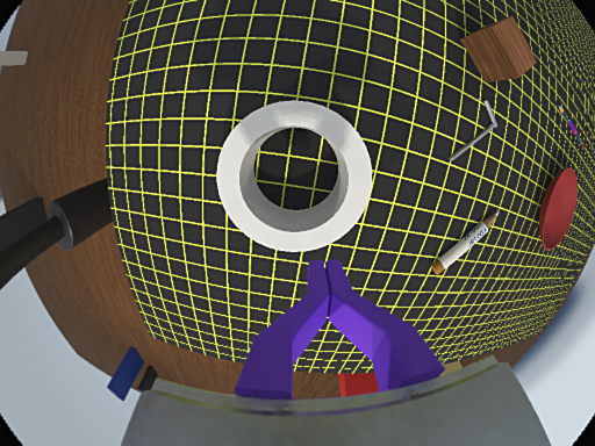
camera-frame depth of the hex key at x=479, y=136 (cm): 16.1
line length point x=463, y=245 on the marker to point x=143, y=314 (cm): 47.8
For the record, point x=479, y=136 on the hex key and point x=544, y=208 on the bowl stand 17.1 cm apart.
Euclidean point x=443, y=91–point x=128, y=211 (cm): 36.9
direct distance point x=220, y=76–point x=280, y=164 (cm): 10.1
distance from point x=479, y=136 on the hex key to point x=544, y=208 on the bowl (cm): 17.1
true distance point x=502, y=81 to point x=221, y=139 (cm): 32
